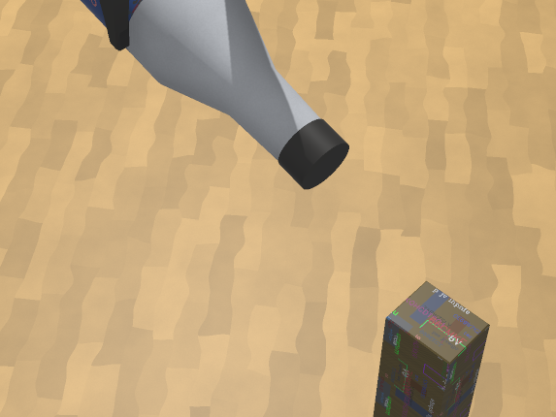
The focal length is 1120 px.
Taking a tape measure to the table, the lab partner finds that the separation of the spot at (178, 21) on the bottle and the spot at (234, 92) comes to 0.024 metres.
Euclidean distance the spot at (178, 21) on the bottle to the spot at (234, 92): 0.024 metres
